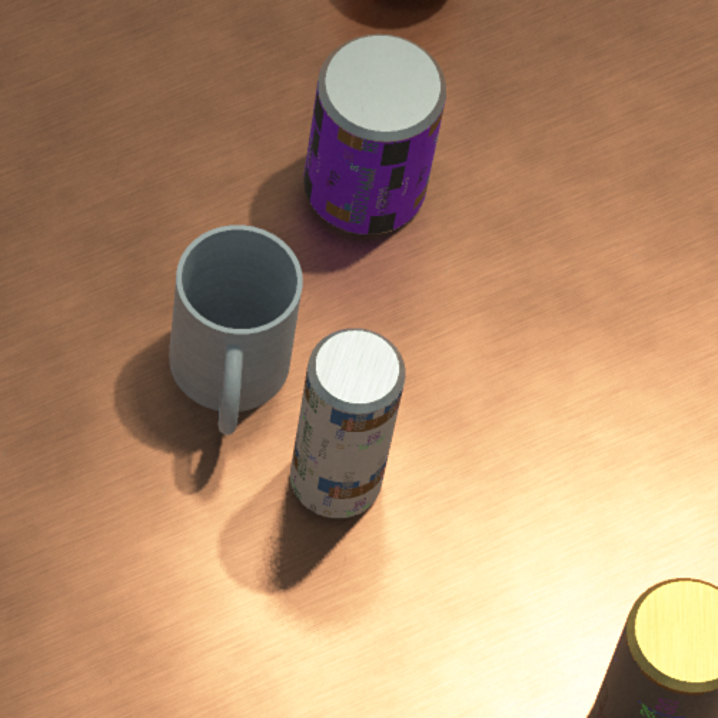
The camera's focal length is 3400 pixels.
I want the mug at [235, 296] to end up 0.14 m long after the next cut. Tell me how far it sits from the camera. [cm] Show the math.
True span ≈ 10.9 cm
Opposite edges: (218, 413), (247, 226)
Span in pixels = √((247 − 218)² + (413 − 226)²) = 189 px
Distance = focal length × true span / span in pixels = 3400 × 10.9 / 189 = 196.1 cm
